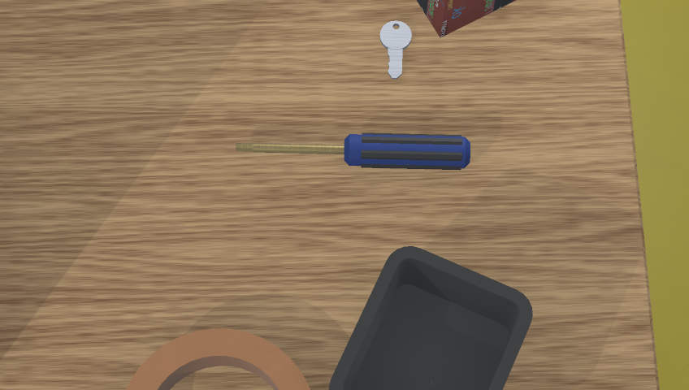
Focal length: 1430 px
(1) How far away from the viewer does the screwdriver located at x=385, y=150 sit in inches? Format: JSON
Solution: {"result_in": 32.3}
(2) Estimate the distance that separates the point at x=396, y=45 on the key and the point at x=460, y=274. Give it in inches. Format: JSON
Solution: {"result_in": 6.7}
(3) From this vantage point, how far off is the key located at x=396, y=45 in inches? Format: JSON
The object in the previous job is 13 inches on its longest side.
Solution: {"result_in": 33.9}
